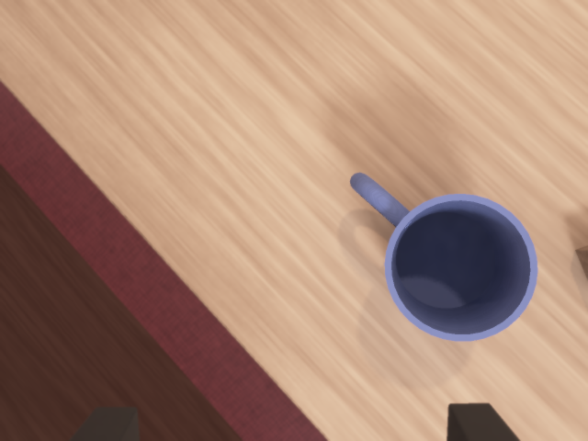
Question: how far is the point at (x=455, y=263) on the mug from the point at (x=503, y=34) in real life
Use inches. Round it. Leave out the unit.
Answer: 6

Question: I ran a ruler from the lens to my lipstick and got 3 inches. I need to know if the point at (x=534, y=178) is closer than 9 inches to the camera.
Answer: no

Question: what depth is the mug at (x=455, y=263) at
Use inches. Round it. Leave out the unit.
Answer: 13

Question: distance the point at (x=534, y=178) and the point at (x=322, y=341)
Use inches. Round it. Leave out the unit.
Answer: 6

